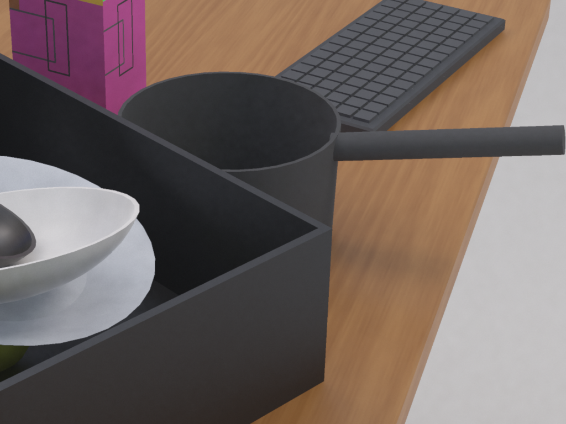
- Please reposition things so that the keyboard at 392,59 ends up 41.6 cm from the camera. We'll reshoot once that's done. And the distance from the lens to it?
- 143.7 cm
